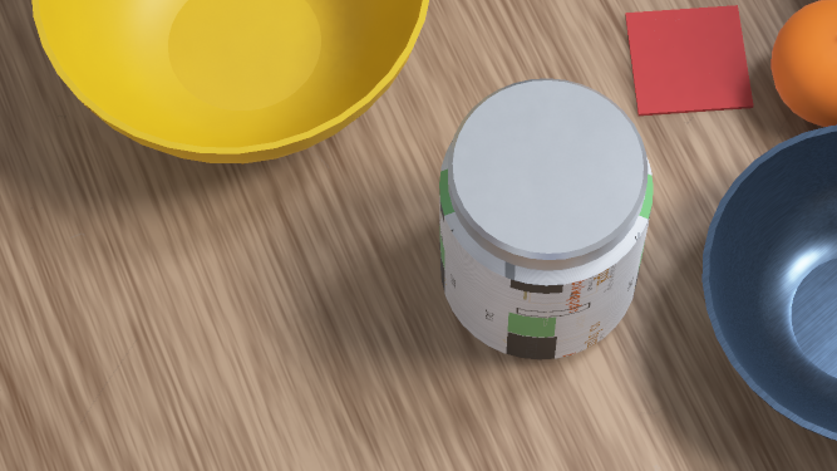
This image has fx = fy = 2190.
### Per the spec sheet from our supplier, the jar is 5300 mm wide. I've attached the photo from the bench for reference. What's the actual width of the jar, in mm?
5300 mm can't be right. It looks like about 86 mm.

